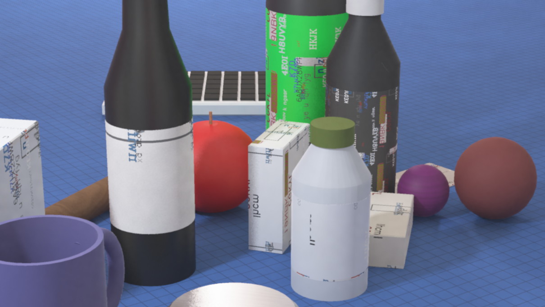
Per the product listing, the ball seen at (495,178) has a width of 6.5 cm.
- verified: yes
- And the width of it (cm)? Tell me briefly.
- 6.5 cm
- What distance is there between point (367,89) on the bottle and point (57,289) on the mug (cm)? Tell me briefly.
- It comes to 36 cm.
